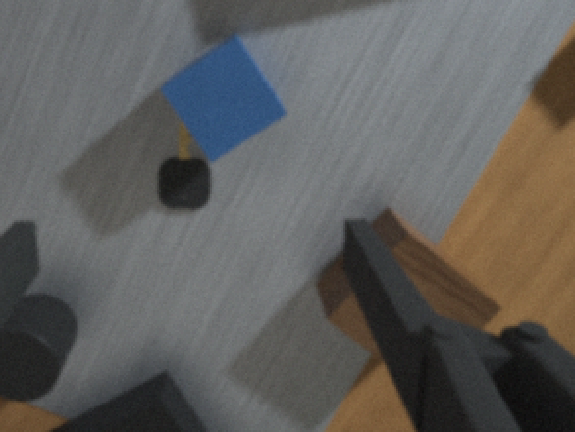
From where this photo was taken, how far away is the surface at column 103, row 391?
329 mm

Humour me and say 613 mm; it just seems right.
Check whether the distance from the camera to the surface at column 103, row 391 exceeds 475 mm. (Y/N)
N

